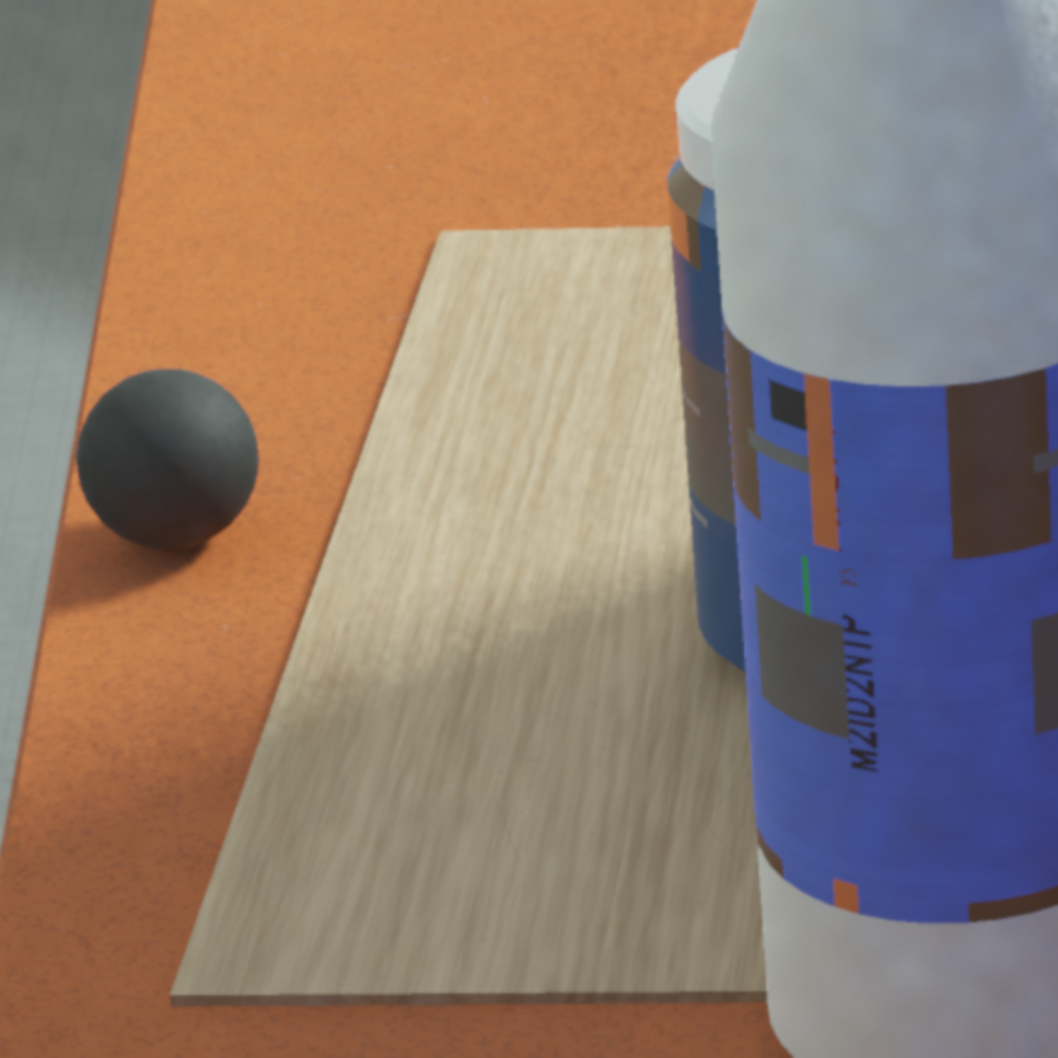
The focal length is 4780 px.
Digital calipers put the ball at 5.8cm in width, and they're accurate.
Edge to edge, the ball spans 5.8cm.
